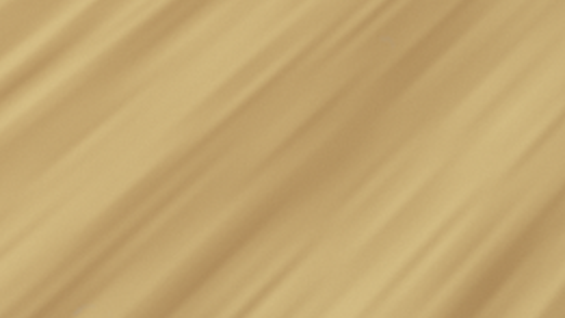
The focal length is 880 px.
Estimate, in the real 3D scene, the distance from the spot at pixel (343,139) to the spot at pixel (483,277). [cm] 3.7
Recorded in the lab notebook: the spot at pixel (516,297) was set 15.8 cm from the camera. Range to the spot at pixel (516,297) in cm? 15.8
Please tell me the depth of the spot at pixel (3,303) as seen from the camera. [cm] 15
